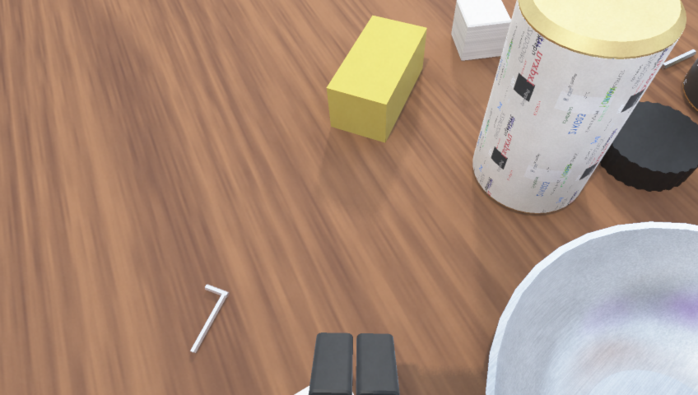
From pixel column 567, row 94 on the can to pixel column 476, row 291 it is 0.112 m.
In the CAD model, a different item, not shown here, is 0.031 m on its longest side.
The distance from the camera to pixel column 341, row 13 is 0.394 m.
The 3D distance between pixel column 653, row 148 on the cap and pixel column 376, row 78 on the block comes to 0.169 m.
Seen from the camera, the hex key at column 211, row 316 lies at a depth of 0.252 m.
